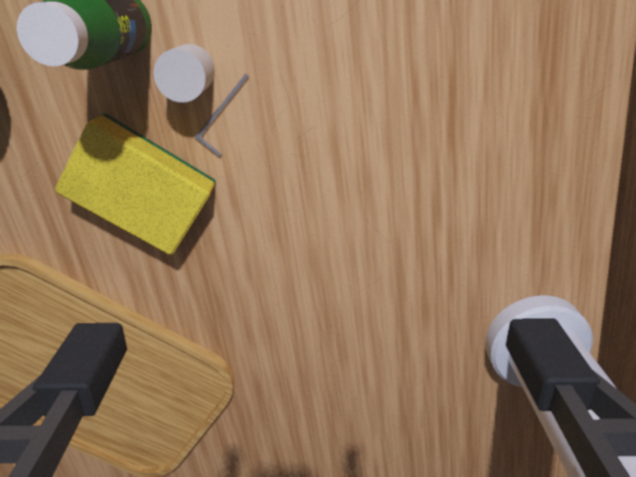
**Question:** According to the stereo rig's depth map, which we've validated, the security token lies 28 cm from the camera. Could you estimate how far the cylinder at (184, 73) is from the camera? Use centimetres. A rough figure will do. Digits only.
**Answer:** 34

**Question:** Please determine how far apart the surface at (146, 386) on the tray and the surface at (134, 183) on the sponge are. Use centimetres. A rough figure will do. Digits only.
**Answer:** 22

